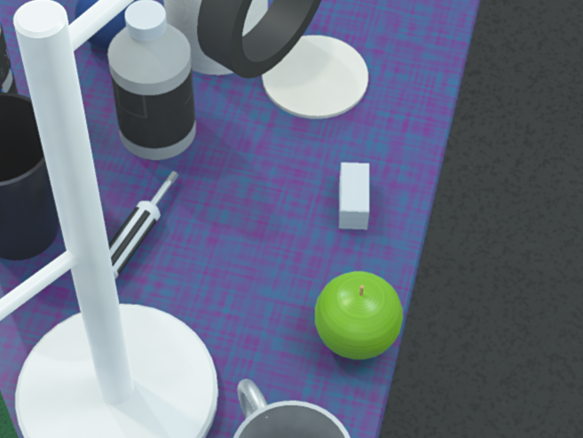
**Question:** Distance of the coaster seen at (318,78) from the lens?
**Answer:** 108.5 centimetres

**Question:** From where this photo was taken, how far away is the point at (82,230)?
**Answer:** 71.6 centimetres

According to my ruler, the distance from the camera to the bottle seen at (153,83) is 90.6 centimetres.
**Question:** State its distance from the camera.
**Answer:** 90.6 centimetres

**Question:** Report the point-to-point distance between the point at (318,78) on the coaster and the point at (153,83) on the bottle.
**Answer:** 16.9 centimetres

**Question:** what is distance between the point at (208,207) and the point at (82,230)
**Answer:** 28.3 centimetres

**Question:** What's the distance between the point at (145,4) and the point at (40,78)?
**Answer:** 33.2 centimetres

